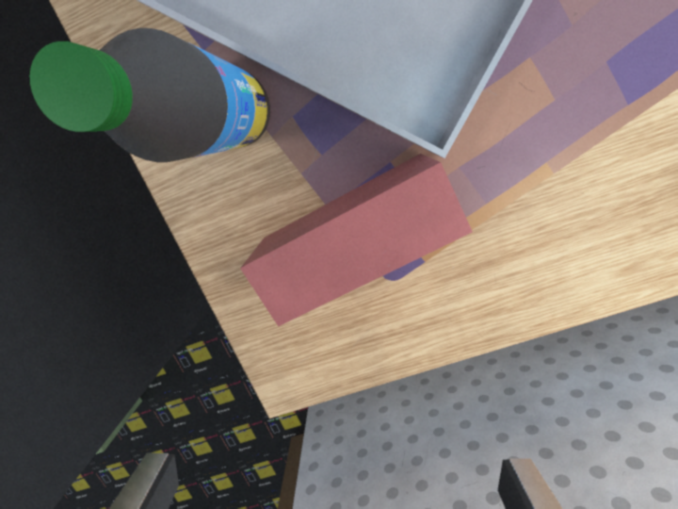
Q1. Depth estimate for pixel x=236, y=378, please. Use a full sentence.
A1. Relative to the camera, pixel x=236, y=378 sits at a depth of 1478 mm.

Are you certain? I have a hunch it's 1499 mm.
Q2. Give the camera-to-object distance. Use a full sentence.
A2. The depth at pixel x=236, y=378 is 1478 mm.

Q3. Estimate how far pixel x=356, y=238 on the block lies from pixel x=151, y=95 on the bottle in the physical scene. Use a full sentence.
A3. In the real scene, pixel x=151, y=95 on the bottle and pixel x=356, y=238 on the block are separated by 156 mm, point to point.

